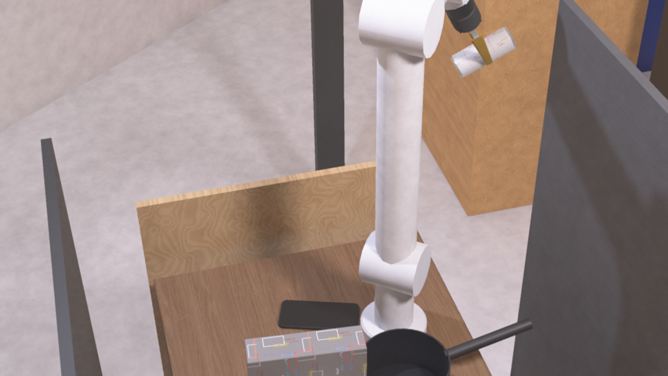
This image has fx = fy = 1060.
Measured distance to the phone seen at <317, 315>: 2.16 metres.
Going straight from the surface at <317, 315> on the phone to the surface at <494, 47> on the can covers 0.67 metres.
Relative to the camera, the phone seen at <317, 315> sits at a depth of 2.16 metres.
